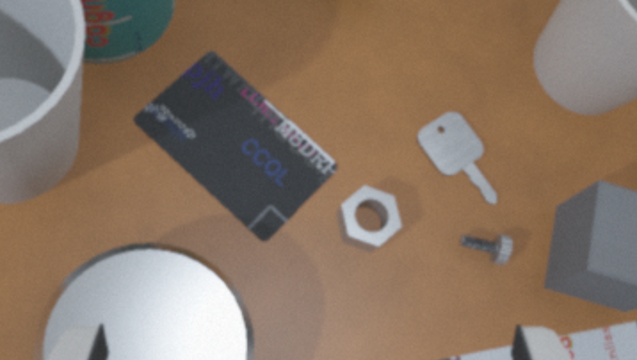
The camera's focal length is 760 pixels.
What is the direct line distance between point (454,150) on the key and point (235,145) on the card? 10.9 cm
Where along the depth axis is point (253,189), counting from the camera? 35.7 cm
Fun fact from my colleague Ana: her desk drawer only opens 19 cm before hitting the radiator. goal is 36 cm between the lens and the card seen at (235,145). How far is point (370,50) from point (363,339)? 14.8 cm
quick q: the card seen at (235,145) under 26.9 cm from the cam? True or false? false
